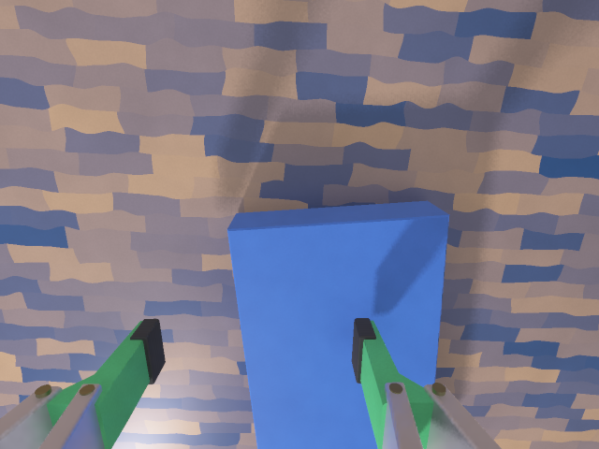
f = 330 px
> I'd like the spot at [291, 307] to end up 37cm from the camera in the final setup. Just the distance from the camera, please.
17cm
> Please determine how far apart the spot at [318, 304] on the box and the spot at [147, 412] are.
15cm
